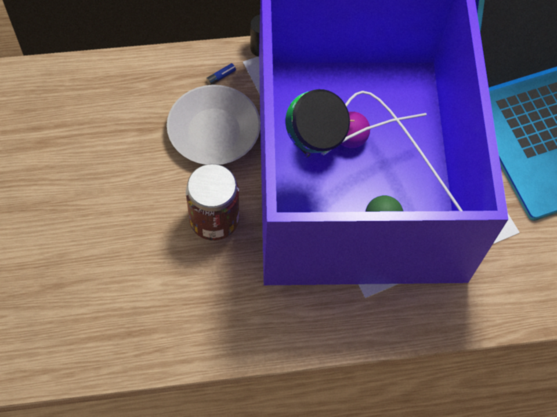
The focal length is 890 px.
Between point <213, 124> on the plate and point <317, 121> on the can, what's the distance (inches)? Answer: 10.1
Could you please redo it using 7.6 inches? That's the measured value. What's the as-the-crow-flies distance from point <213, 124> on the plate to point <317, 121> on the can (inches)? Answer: 7.6
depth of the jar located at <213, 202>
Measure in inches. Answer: 36.1
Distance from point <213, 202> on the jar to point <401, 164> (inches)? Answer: 9.7
